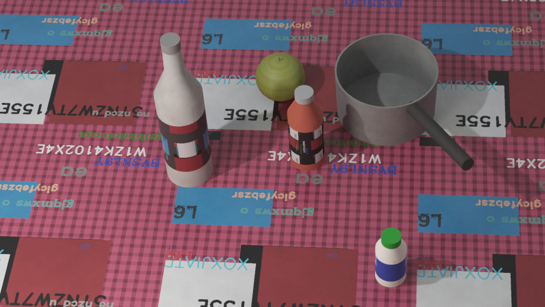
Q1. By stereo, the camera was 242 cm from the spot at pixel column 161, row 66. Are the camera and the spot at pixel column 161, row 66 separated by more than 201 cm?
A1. Yes

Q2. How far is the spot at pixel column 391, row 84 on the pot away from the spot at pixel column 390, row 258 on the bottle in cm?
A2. About 42 cm

